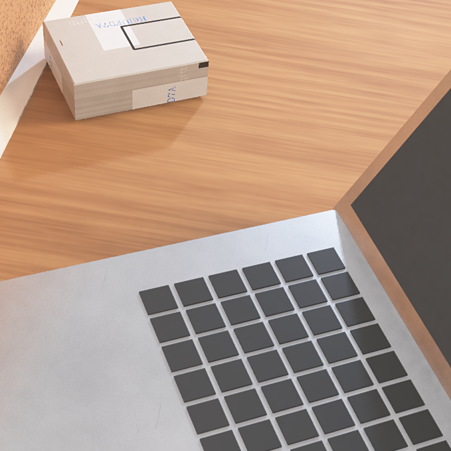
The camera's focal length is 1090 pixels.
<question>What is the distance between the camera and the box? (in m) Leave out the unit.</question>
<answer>0.667</answer>
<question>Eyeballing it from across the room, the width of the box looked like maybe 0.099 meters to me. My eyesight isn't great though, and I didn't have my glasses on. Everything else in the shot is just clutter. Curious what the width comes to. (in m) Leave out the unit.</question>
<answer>0.092</answer>
